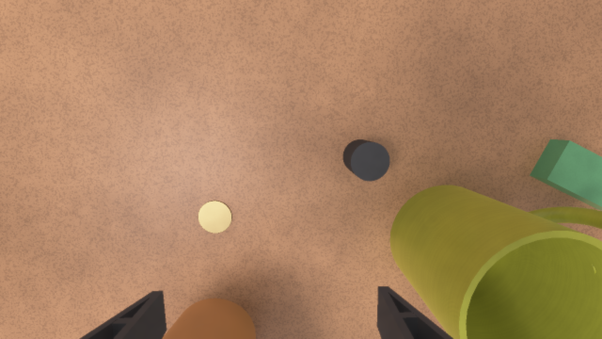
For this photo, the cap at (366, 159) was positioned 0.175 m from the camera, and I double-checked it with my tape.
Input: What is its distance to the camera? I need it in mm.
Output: 175mm
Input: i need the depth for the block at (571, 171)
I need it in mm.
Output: Approx. 193mm
